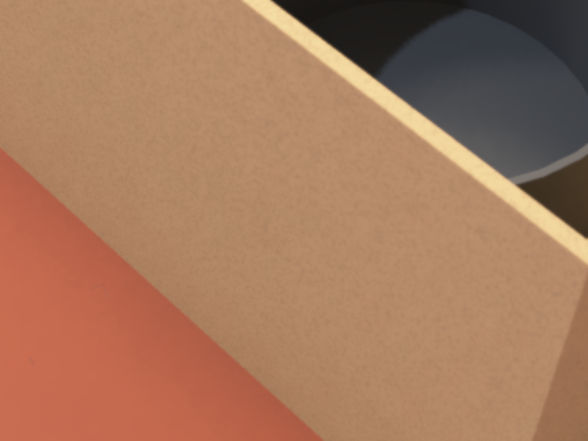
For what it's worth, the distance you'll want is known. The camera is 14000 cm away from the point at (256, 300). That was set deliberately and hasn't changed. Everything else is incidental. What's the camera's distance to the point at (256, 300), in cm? Roughly 46.9 cm. The 14000 cm figure must have the wrong number or unit.
